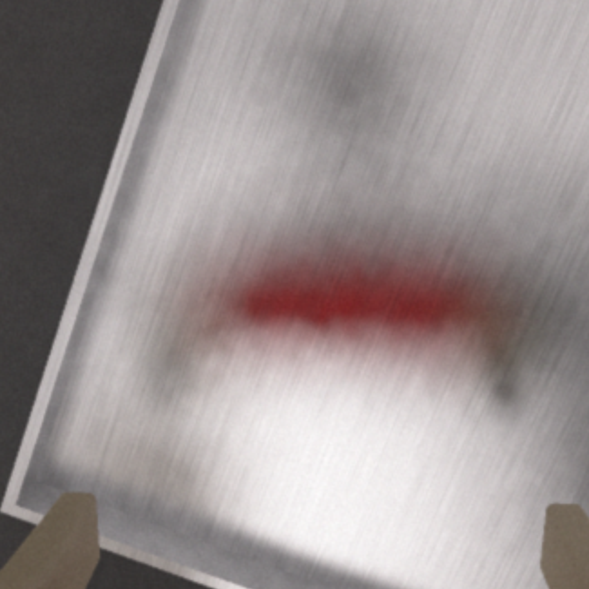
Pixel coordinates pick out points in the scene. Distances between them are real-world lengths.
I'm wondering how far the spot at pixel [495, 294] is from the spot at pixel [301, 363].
37 mm
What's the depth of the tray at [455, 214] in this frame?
142 mm
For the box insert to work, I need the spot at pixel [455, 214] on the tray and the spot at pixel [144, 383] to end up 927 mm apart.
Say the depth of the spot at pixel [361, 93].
138 mm
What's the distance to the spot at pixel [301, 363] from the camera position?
150 mm
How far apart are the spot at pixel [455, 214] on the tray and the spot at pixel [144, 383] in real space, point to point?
64 mm
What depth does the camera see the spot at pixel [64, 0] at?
141 mm
